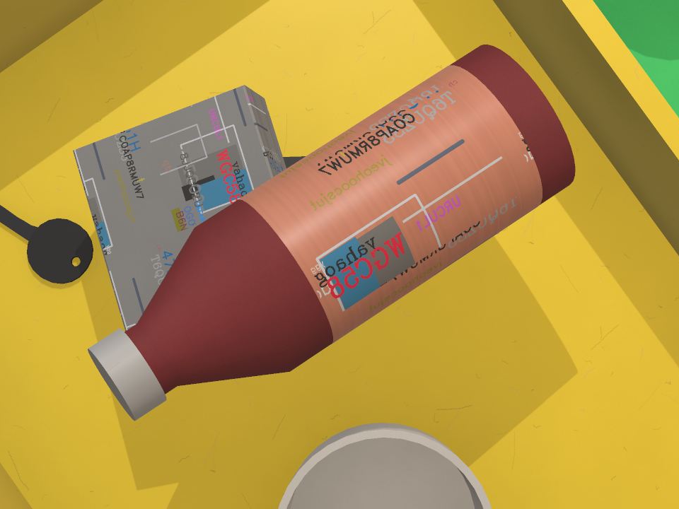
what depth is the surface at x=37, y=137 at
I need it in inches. 30.8 inches
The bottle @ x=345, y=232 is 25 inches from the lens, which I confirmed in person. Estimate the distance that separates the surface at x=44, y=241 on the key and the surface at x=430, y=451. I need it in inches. 7.3 inches
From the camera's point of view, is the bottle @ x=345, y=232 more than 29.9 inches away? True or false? False
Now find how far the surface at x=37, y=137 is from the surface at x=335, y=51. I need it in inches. 5.2 inches
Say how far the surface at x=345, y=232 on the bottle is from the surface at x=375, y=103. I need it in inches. 6.4 inches
